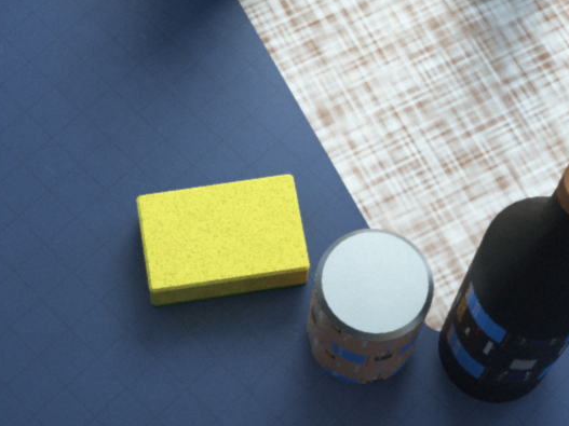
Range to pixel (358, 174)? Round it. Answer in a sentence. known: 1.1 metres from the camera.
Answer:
It's 1.1 metres, as stated.
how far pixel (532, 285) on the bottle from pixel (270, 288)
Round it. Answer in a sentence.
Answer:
It comes to 0.26 metres.
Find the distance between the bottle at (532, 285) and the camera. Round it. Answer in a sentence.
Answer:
The depth is 0.85 metres.
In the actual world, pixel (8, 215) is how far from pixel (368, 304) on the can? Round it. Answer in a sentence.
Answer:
It comes to 0.29 metres.
